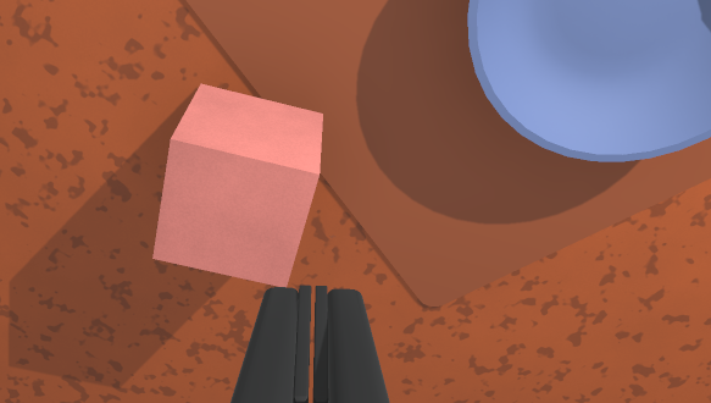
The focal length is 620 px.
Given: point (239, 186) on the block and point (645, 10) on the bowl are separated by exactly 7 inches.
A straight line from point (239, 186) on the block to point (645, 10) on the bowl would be 7 inches long.
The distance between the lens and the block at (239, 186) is 9 inches.
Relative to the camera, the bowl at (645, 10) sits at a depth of 10 inches.
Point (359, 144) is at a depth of 11 inches.
